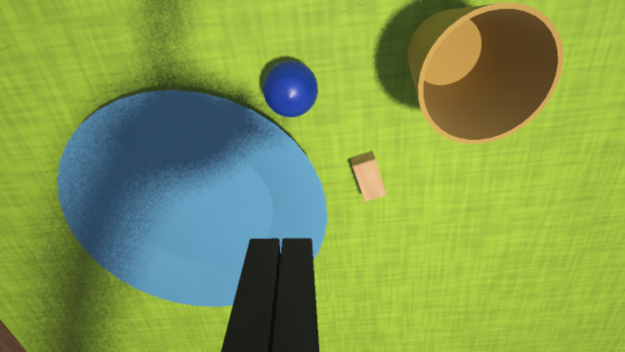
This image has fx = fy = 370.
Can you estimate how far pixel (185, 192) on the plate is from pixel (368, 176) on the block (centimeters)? 17.5cm
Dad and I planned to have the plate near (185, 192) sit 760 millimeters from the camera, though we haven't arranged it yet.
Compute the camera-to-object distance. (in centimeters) 35.1cm
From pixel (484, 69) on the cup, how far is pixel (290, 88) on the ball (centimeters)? 15cm
